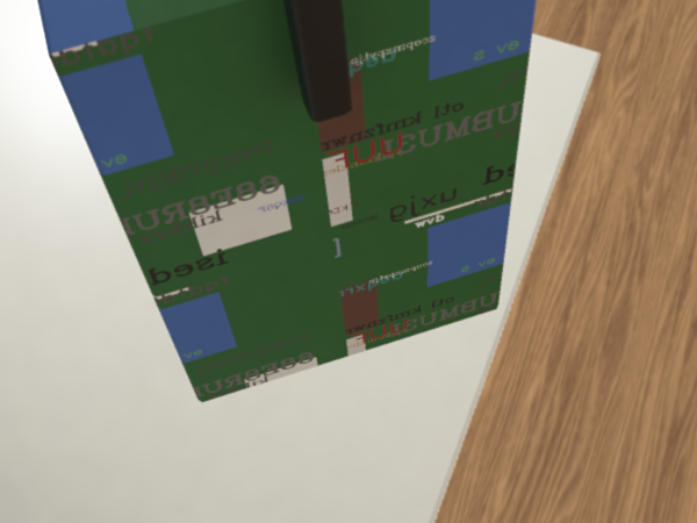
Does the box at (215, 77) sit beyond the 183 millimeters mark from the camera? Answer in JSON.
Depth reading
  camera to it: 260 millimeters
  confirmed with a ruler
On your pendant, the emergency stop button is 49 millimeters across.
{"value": true}
